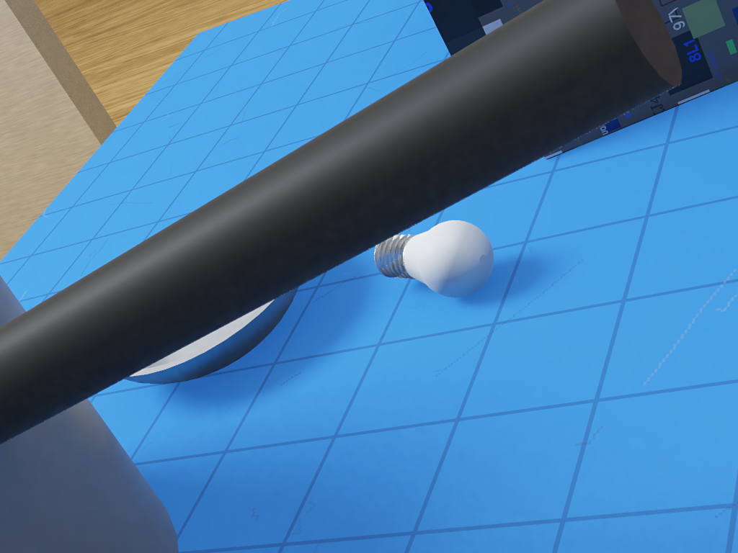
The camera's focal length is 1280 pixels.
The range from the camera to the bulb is 37.1 cm.
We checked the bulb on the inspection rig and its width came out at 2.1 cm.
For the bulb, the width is 2.1 cm.
